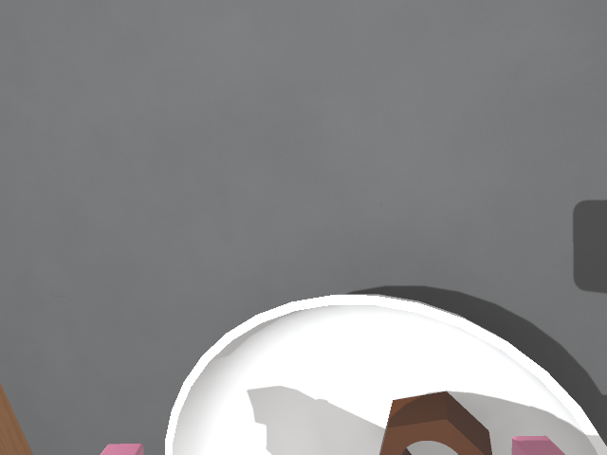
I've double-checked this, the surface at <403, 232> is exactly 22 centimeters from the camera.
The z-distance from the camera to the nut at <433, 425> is 20.1 centimeters.
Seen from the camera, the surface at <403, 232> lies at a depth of 22 centimeters.
